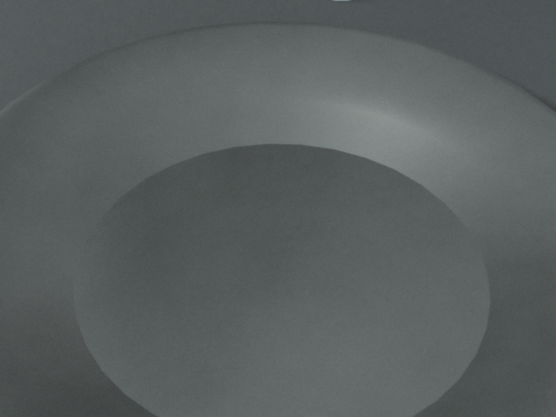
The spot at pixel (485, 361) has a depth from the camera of 61.6 cm.
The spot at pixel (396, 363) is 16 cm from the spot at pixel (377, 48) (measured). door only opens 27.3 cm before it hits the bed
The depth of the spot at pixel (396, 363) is 61.7 cm.
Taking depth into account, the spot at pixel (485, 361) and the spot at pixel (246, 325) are 8.8 cm apart.
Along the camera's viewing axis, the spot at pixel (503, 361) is 61.5 cm out.
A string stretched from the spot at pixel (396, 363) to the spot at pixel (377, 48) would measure 16 cm.
